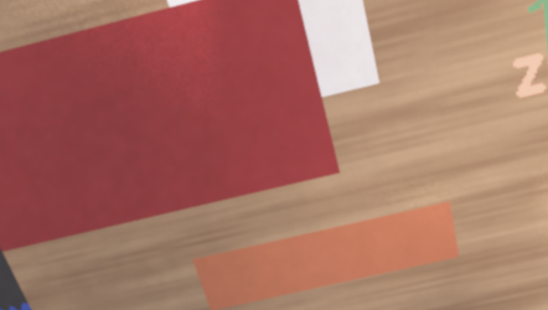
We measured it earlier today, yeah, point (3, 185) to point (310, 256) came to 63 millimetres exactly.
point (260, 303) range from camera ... 132 millimetres
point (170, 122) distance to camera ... 114 millimetres
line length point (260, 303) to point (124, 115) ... 50 millimetres
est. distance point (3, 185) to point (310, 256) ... 63 millimetres
